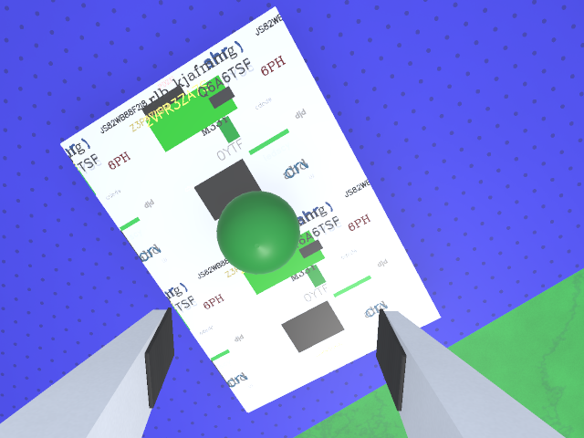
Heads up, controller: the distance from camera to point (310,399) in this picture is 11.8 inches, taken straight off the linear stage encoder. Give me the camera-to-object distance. The camera is 11.8 inches from point (310,399).
